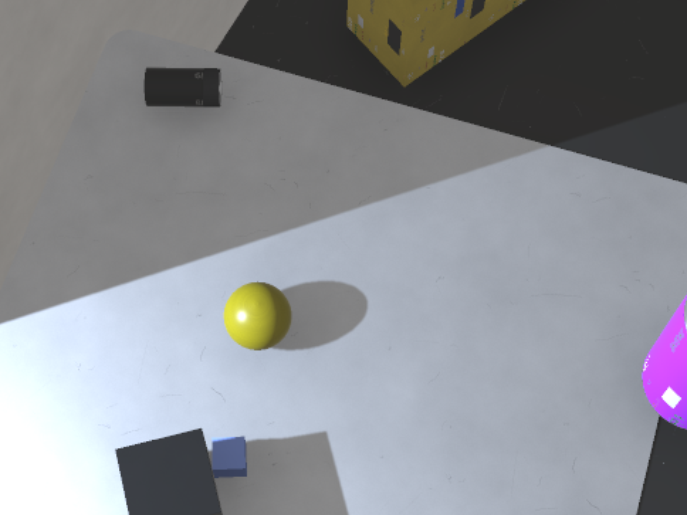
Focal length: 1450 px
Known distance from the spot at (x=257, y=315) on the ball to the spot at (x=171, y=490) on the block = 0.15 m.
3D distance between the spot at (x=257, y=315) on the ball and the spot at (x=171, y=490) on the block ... 0.15 m
